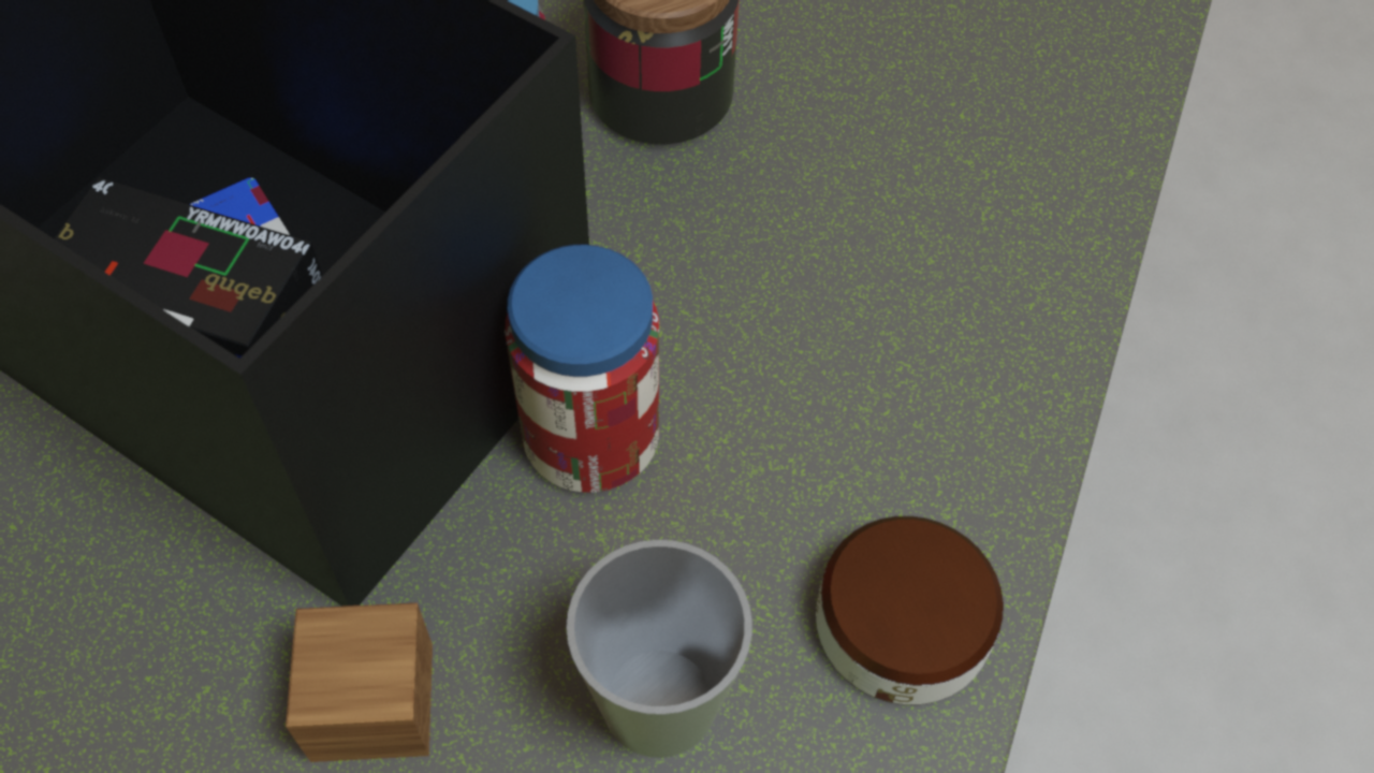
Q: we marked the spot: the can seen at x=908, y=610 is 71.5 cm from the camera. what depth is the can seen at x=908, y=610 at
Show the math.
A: Distance from the camera = 71.5 cm (from the question)
There's nothing to calculate: the depth is 71.5 cm.
